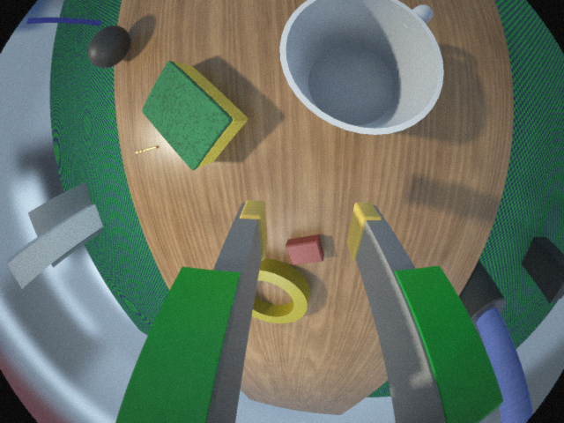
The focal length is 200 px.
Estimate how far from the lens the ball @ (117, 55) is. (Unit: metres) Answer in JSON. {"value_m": 0.145}
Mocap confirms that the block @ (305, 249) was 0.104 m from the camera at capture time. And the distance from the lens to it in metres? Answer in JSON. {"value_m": 0.104}
